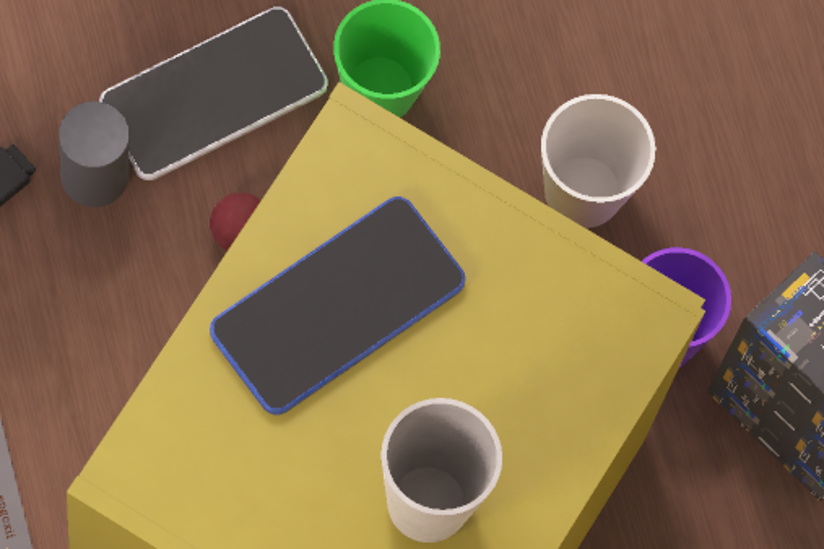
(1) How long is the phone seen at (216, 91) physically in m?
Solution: around 0.13 m
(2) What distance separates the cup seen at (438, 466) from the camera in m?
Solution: around 2.27 m
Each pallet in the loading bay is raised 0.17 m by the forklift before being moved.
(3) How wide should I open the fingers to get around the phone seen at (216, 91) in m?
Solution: around 0.07 m
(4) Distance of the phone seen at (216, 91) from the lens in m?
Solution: around 2.64 m
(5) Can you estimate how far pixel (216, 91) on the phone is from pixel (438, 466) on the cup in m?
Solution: around 0.45 m
